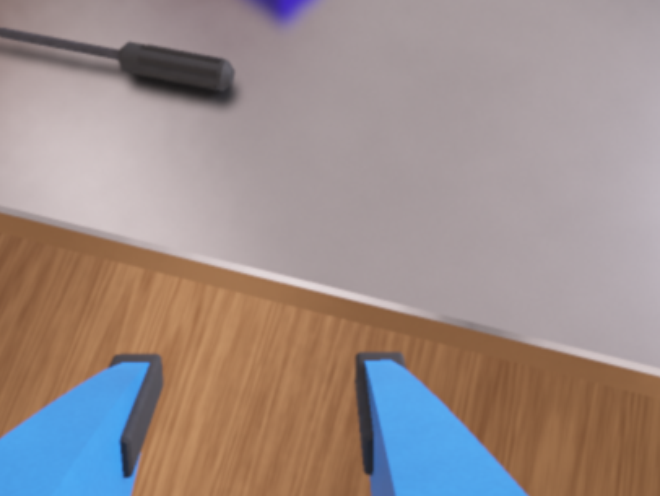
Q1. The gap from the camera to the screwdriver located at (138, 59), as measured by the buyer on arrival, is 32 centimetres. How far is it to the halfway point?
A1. Going by the figure you gave, it's 16 centimetres.

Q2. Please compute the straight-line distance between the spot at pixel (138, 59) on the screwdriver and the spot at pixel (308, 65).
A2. Straight line: 7 centimetres.

